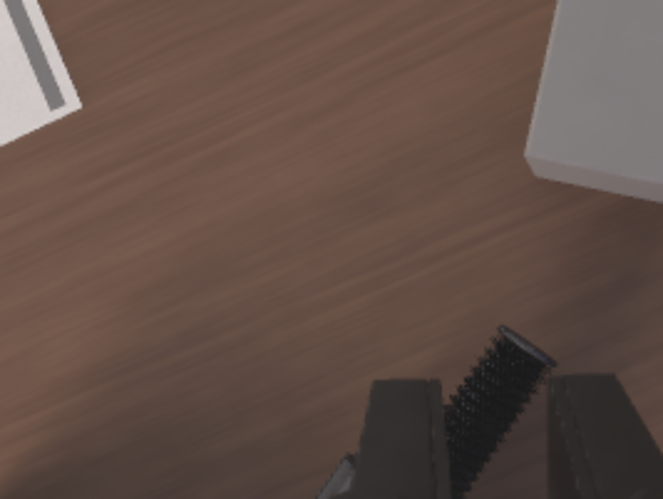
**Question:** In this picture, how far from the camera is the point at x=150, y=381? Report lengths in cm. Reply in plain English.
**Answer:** The scene depth at the point at x=150, y=381 is 28.1 centimetres.

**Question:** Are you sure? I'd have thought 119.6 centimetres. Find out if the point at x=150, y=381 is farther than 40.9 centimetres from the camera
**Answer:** no

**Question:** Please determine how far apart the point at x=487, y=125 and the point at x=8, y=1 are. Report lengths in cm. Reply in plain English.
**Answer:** The direct distance between the point at x=487, y=125 and the point at x=8, y=1 works out to 8.9 centimetres.

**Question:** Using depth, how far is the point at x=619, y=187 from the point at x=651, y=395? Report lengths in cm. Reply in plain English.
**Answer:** The 3D distance between the point at x=619, y=187 and the point at x=651, y=395 comes to 3.8 centimetres.

